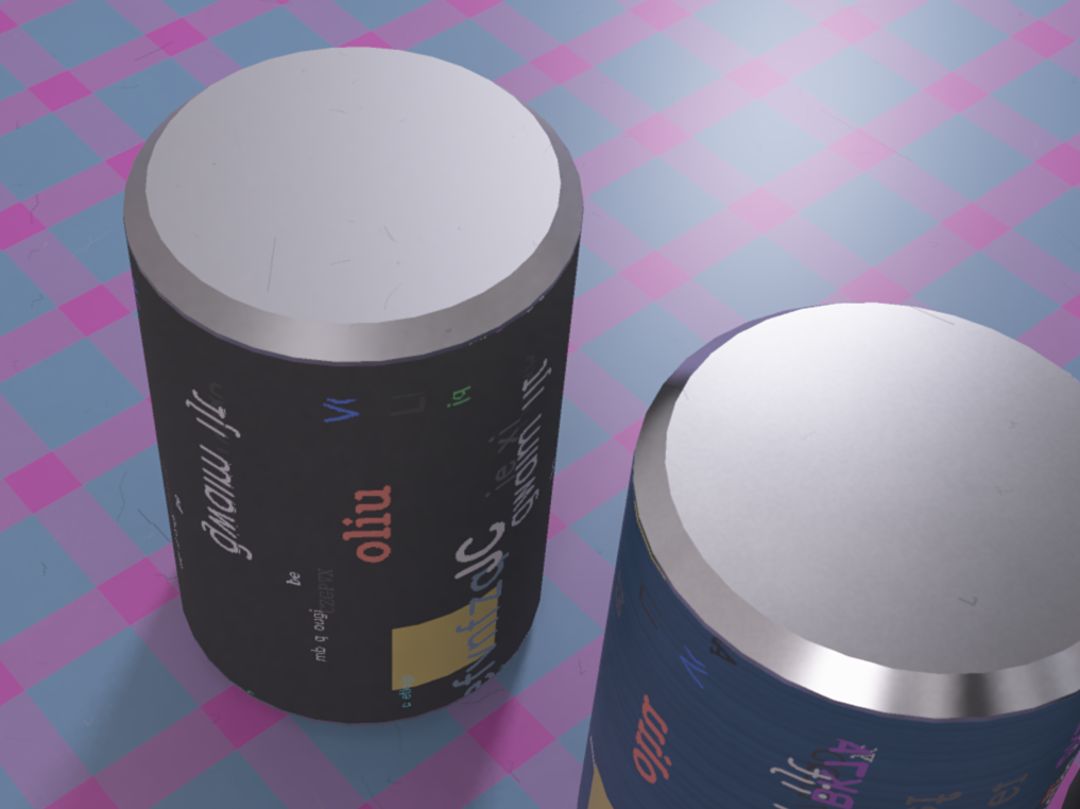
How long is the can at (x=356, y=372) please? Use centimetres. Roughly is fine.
13 centimetres.
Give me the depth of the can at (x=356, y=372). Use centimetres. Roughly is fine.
27 centimetres.
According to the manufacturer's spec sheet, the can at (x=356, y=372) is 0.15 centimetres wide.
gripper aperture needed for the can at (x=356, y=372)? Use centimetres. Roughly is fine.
0.15 centimetres can't be right. It looks like about 7 centimetres.
